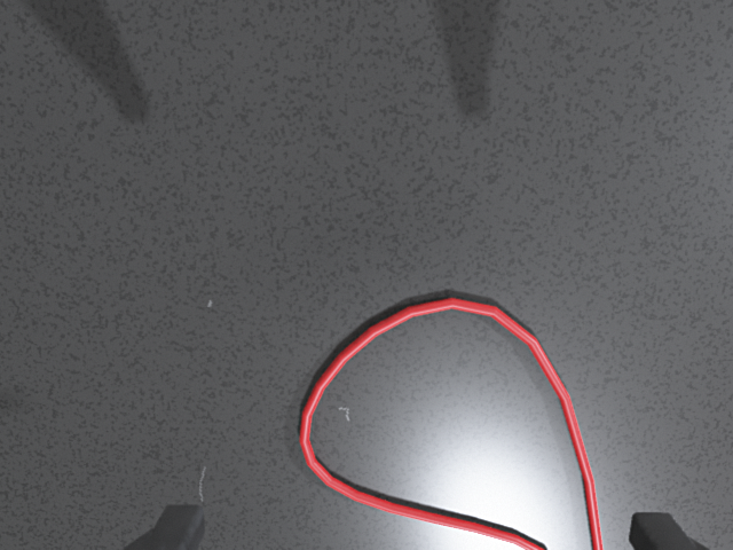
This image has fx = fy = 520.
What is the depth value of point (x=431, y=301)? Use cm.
Around 18.2 centimeters.
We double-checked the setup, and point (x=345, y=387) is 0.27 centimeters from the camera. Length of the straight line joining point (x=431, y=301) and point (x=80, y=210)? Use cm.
Around 12.3 centimeters.
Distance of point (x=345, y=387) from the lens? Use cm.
I think there's been a mix-up: it looks like 19.2 centimeters, not 0.27 centimeters.
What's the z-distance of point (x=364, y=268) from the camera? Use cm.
Around 17.9 centimeters.
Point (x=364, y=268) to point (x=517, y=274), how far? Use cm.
Around 5.3 centimeters.
